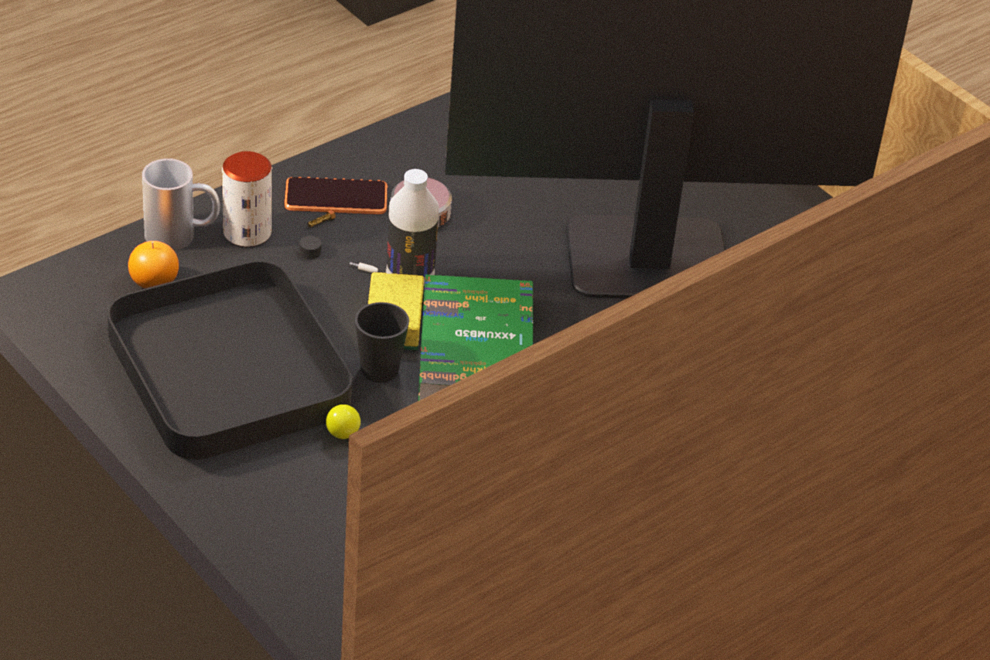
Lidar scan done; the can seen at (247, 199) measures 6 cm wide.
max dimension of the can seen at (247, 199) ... 12 cm
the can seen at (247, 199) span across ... 6 cm
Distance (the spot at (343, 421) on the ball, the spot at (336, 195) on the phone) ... 45 cm
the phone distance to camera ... 306 cm
